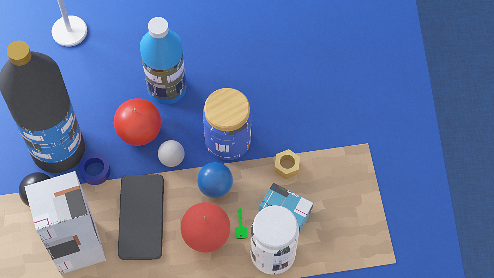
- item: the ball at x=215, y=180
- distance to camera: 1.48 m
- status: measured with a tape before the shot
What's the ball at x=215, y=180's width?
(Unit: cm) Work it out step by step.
Depth ≈ 148.0 cm (from the question)
Edges: (202, 192), (227, 167)
Size in pixels = √((227 - 202)² + (192 - 167)²) = 35 px
Focal length ≈ 950 px
Physical size = depth × size in pixels / focal length = 148.0 × 35 / 950 = 5.5 cm
